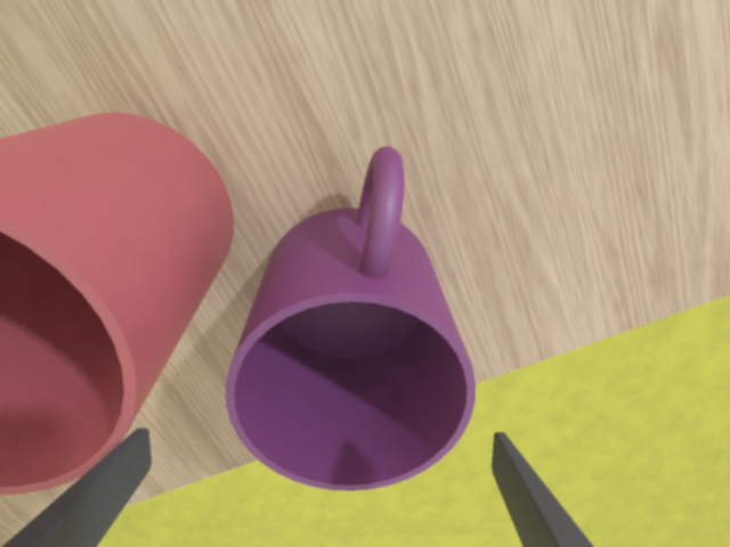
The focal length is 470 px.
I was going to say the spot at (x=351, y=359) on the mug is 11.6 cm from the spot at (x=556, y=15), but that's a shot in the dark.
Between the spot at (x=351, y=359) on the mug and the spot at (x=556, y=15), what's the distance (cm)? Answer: 17.8
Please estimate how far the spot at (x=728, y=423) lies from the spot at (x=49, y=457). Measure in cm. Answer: 169.5
